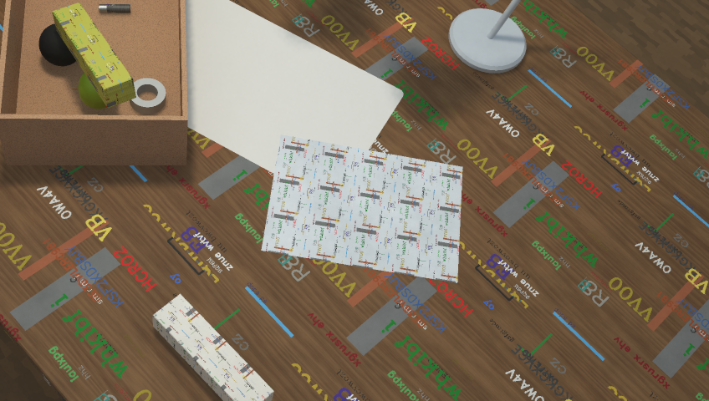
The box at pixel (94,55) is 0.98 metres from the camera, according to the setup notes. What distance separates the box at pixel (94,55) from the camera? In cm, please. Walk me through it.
Distance = 98.0 cm, as given
So the depth is 98.0 cm.
